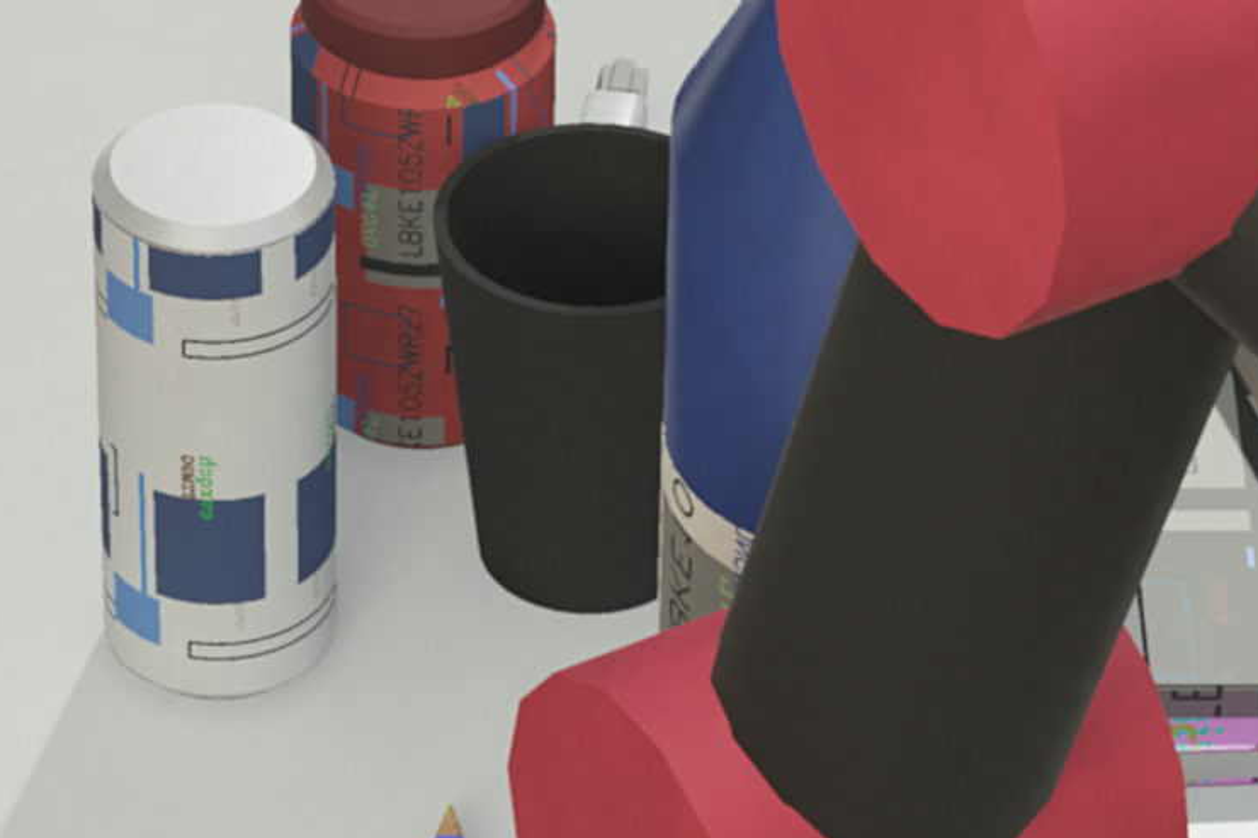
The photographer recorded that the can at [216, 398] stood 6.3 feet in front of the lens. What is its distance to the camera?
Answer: 6.3 feet
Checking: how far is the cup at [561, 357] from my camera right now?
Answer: 6.4 feet
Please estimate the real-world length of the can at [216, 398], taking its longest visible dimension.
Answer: 0.5 feet
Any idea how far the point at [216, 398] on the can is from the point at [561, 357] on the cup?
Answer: 0.3 feet
